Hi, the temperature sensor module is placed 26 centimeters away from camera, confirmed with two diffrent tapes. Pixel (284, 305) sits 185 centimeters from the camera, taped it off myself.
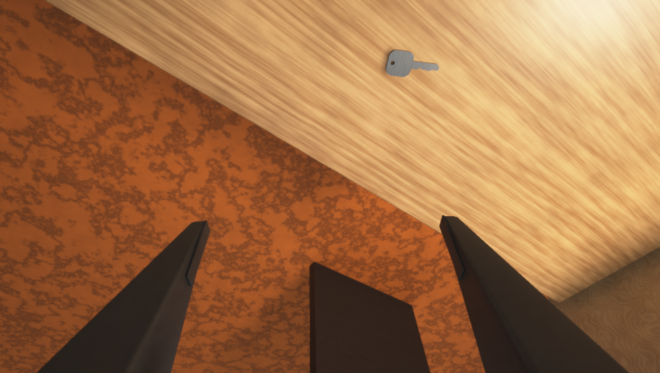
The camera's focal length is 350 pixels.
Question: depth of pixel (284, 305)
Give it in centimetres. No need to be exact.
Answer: 185 centimeters

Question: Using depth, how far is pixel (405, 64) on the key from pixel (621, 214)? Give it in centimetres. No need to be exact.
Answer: approx. 40 centimeters

